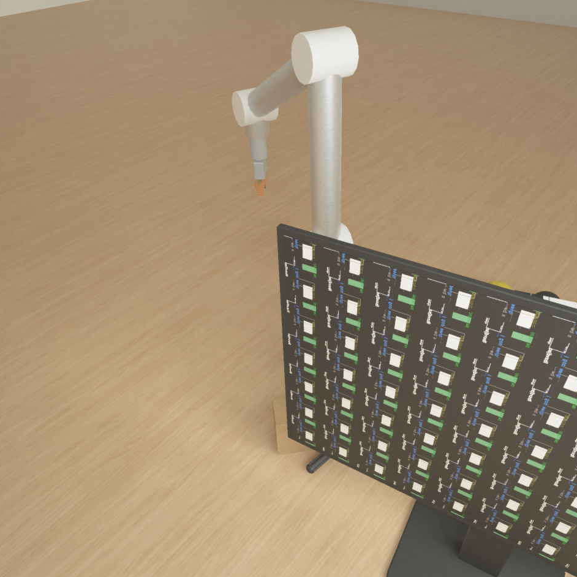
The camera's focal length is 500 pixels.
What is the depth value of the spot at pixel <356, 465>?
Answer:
about 28 in
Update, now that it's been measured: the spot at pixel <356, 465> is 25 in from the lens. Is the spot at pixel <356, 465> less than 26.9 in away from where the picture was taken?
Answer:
yes
